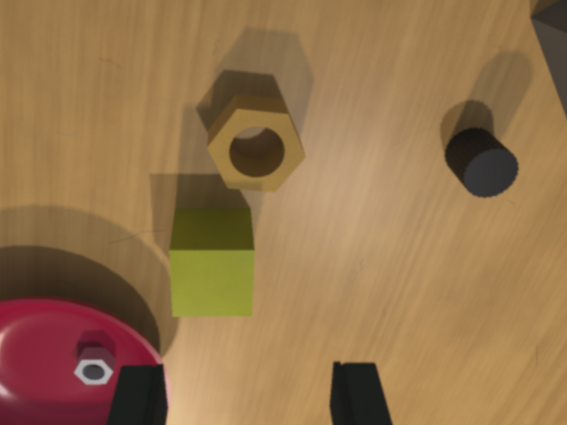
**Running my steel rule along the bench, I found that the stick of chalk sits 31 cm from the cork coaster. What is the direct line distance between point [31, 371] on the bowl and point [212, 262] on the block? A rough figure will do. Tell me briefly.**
Looks like 15 cm.

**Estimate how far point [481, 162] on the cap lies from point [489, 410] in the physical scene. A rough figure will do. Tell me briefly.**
20 cm

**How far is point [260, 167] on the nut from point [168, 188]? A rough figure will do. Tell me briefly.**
The distance is about 5 cm.

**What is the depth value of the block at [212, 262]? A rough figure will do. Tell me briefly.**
The depth is 26 cm.

